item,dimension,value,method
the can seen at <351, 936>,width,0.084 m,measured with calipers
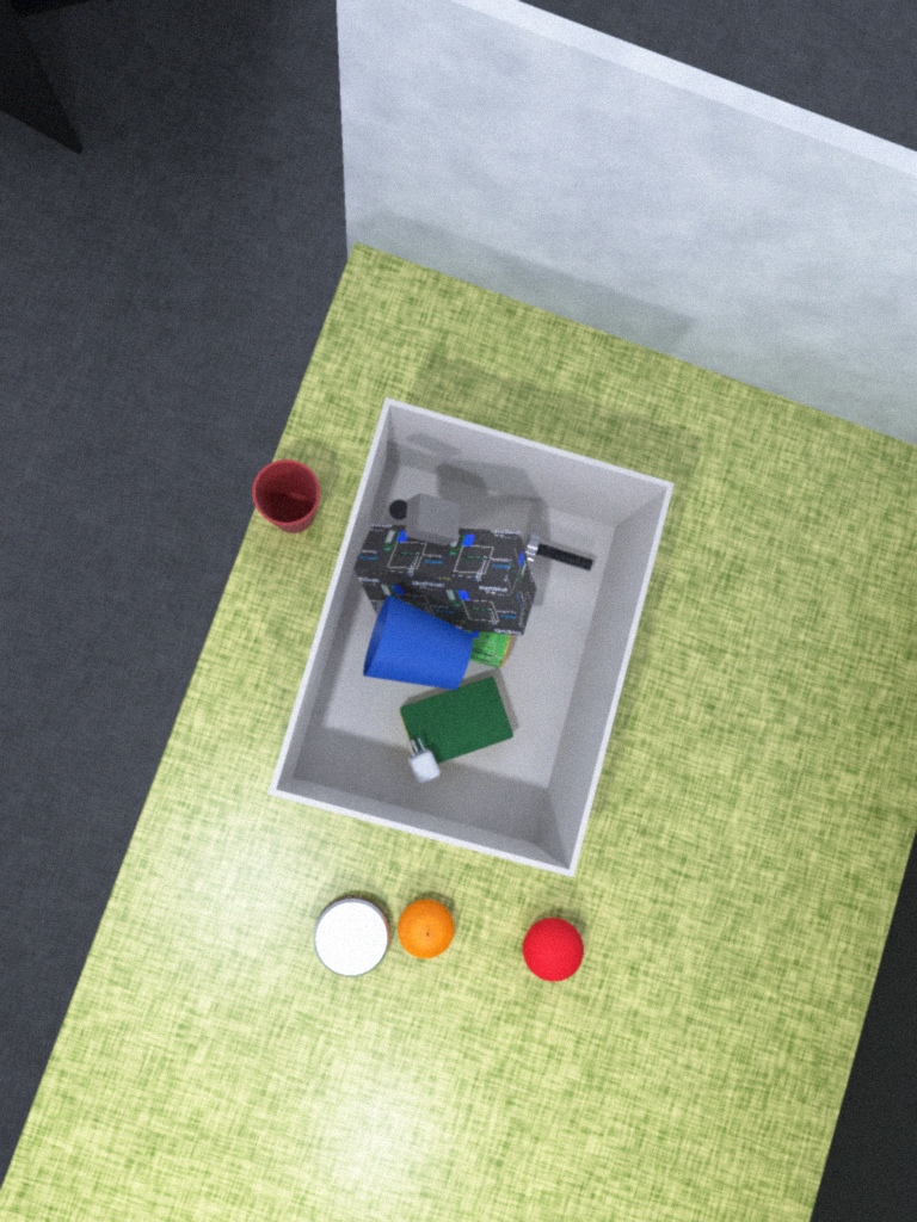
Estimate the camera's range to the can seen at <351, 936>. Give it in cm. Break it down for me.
Physical size ≈ 8.4 cm, as given
Endpoints: (313, 936), (389, 936)
Apparent size = 389 - 313 = 76 px
Focal length ≈ 1030 px
Distance from the camera = focal length * physical size / apparent size = 1030 * 8.4 / 76 = 113.8 cm
